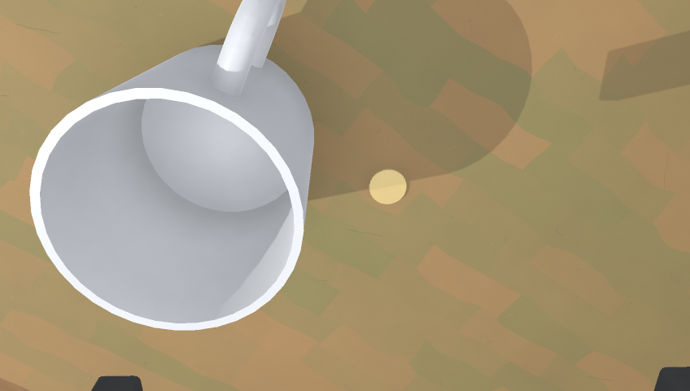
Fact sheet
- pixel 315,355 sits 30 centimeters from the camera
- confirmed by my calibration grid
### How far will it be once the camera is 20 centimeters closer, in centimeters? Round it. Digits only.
10

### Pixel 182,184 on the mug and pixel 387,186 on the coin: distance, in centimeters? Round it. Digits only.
10

